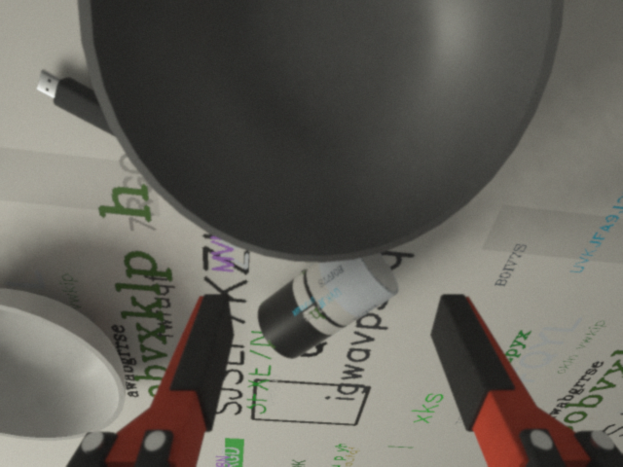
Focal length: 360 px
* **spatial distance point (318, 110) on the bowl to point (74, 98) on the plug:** 0.088 metres
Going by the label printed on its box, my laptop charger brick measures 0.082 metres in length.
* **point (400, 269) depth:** 0.184 metres
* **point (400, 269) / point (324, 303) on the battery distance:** 0.052 metres
